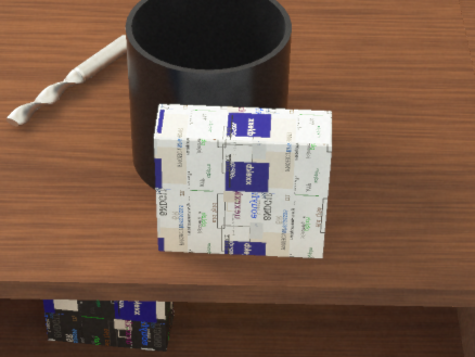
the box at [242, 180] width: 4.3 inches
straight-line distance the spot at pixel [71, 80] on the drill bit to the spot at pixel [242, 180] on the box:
9.1 inches
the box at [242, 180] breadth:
4.3 inches
